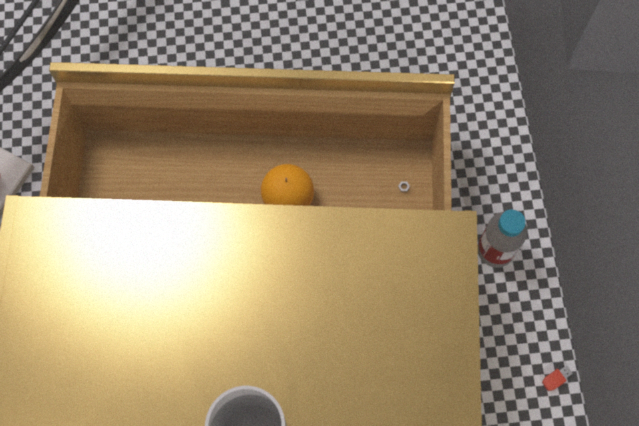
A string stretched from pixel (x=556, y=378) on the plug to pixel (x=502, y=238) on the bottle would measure 0.19m.
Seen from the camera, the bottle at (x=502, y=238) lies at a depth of 1.08m.
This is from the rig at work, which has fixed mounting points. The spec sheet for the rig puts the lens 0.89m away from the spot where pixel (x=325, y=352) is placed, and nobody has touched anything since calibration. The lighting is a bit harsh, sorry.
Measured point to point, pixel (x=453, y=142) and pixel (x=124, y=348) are 0.5m apart.
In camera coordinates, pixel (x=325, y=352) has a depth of 0.89m.
